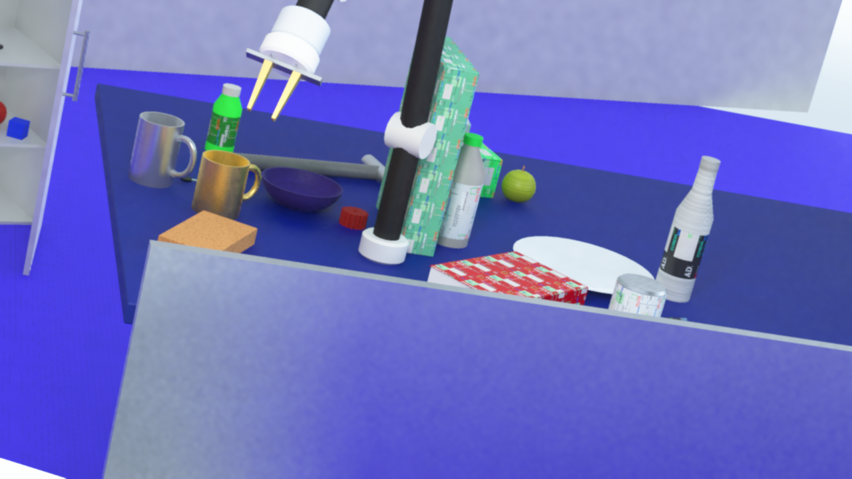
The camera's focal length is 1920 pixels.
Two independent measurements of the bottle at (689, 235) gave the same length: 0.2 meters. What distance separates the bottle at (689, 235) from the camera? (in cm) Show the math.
True size ≈ 20.0 cm (from the question)
Opposite edges: (669, 299), (712, 157)
Apparent size = √((712 - 669)² + (299 - 157)²) = 148 px
Distance = focal length · true size / apparent size = 1920 · 20.0 / 148 = 259.5 cm
